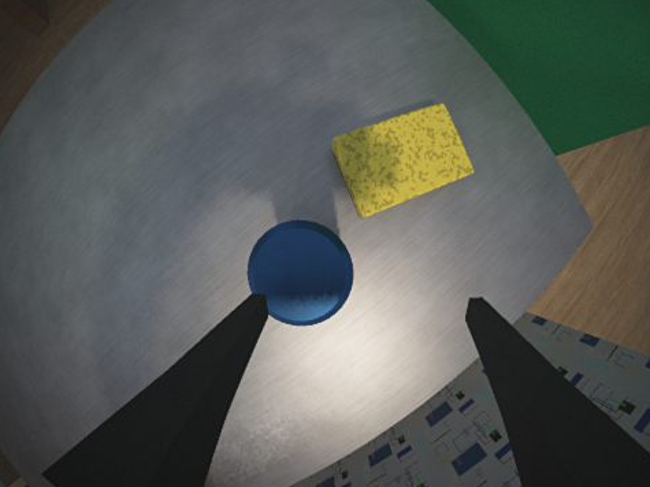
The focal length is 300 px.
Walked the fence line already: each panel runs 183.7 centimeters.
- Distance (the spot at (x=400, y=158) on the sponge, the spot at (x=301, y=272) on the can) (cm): 15
